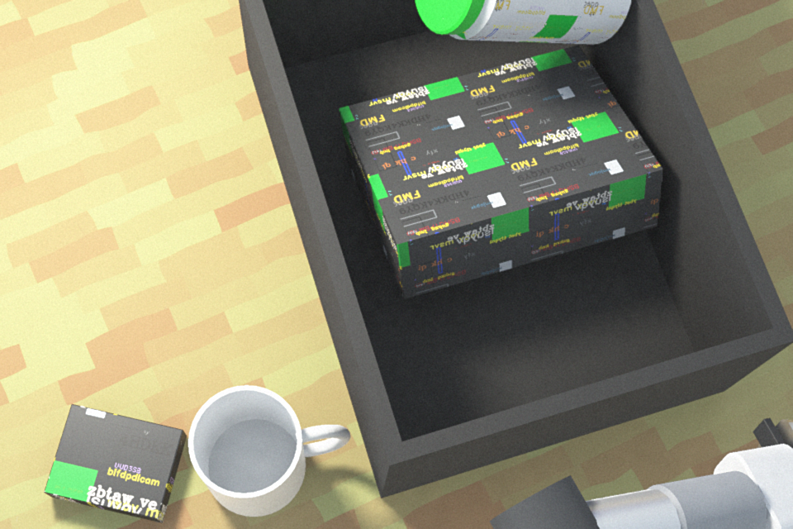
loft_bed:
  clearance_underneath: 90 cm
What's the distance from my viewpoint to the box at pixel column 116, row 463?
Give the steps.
Physical size ≈ 9.4 cm
Endpoints: (57, 449), (174, 476)
Size in pixels = √((174 − 57)² + (476 − 449)²) = 120 px
Focal length ≈ 1230 px
Distance = focal length × physical size / size in pixels = 1230 × 9.4 / 120 = 96.3 cm
